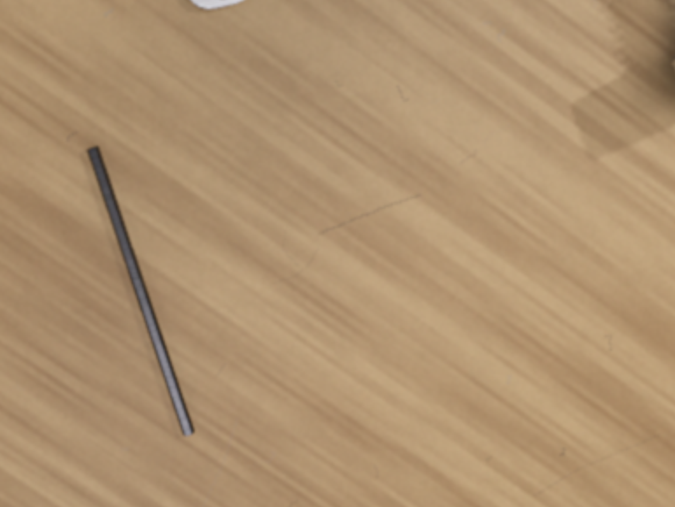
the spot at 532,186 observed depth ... 24.8 centimetres
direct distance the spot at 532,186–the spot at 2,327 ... 15.1 centimetres
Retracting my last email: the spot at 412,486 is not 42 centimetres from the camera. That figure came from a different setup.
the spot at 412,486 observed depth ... 26.1 centimetres
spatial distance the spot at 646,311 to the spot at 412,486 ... 8.2 centimetres
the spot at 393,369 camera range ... 25.3 centimetres
